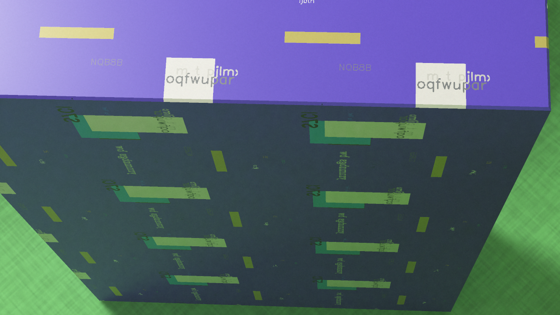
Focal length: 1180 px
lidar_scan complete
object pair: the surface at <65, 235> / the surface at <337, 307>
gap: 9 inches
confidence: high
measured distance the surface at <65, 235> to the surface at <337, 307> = 9 inches
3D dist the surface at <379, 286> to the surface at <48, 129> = 12 inches
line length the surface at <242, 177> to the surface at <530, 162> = 14 inches
